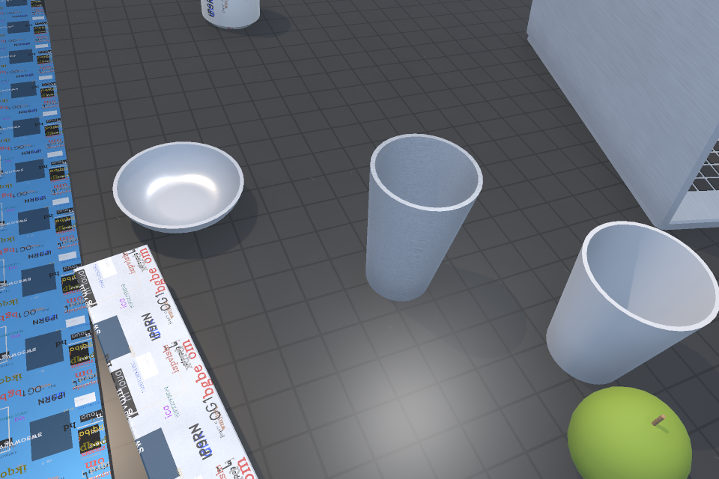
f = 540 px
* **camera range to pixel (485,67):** 65.5 centimeters.
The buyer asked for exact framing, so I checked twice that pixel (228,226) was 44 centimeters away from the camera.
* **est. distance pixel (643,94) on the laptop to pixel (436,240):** 27.3 centimeters.
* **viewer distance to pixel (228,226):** 44 centimeters.
